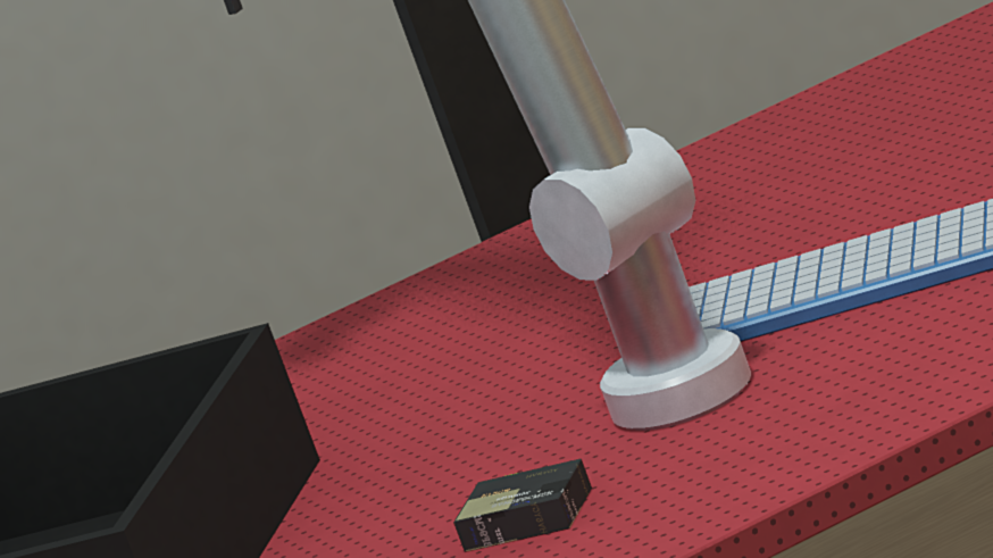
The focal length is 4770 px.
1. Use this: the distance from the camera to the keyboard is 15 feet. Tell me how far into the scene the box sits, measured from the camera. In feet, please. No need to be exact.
14 feet
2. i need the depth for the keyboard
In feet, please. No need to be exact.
15 feet
